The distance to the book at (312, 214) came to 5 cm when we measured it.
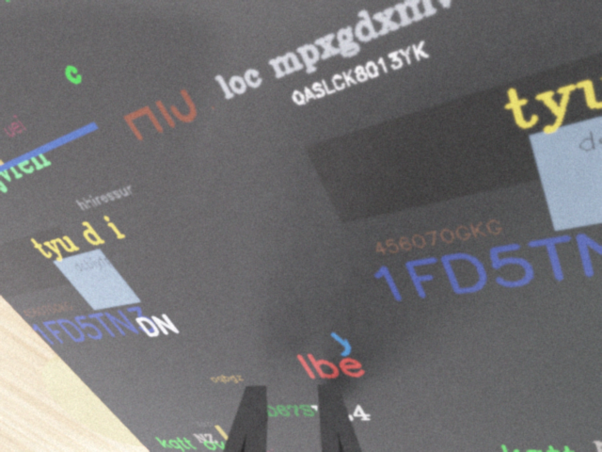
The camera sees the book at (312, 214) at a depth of 5 cm.
